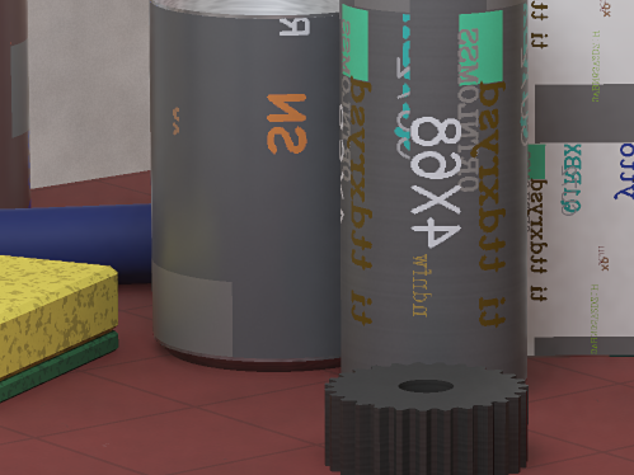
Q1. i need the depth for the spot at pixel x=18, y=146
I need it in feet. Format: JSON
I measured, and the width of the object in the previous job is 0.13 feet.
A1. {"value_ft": 5.4}

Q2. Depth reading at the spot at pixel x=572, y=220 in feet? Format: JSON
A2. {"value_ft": 4.9}

